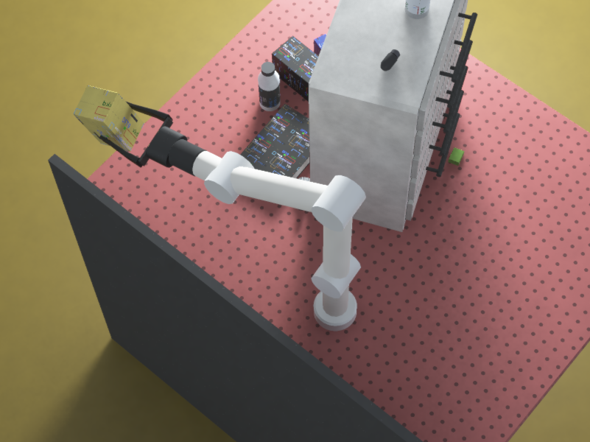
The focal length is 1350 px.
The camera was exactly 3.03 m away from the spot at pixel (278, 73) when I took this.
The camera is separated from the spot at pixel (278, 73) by 3.03 m.
